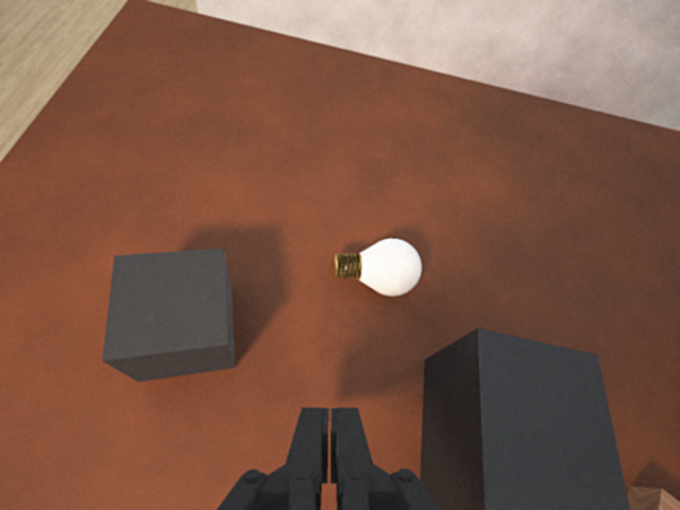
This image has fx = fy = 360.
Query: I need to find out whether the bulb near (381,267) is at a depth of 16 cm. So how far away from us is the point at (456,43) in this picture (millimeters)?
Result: around 545 millimetres
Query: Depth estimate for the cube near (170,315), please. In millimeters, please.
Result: around 161 millimetres
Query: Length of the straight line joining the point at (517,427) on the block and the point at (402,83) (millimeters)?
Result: around 323 millimetres
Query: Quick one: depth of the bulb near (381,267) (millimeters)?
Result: around 215 millimetres
